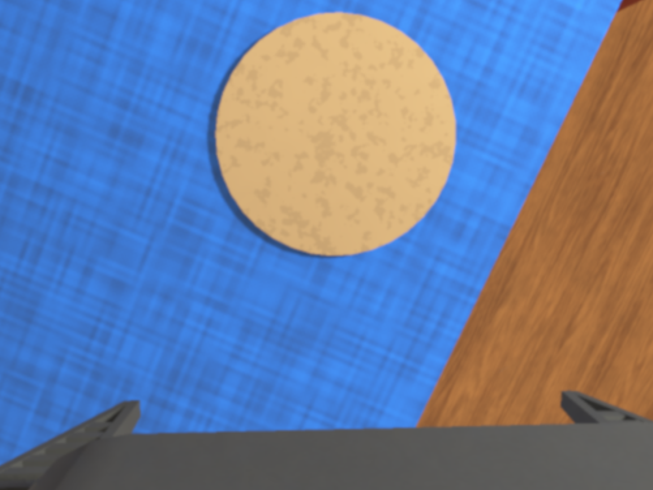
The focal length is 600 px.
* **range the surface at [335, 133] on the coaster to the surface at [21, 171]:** 120 mm
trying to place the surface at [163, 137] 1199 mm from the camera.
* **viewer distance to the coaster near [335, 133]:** 218 mm
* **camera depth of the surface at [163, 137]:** 221 mm
